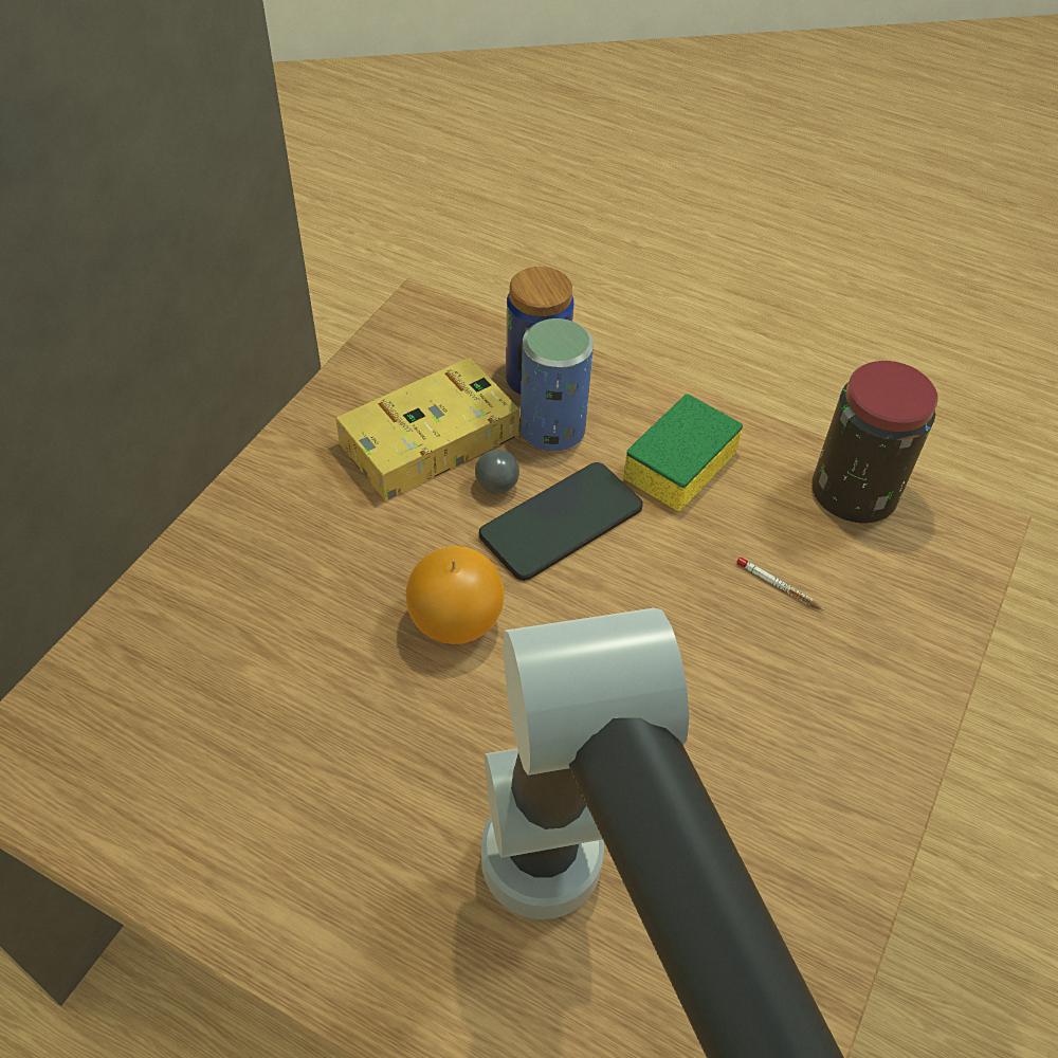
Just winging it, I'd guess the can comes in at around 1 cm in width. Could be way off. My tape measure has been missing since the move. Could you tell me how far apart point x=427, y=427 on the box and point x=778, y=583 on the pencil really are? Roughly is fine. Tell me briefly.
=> I'd say 36 cm.
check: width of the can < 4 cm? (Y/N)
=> N
